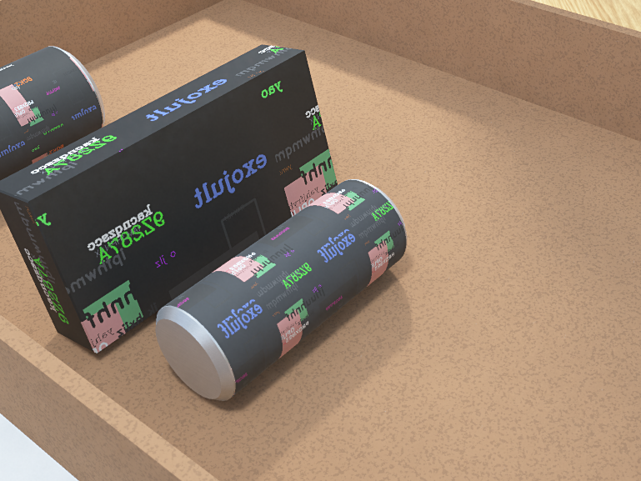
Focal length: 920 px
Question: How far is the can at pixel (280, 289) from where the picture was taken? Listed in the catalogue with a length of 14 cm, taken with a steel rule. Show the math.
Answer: Real span = 14.0 cm (as stated)
Edges: (173, 368), (397, 209)
Span in the image = sqrt((397 - 173)^2 + (368 - 209)^2) = 275 px
Distance = focal length * real span / span in the image = 920 * 14.0 / 275 = 46.8 cm
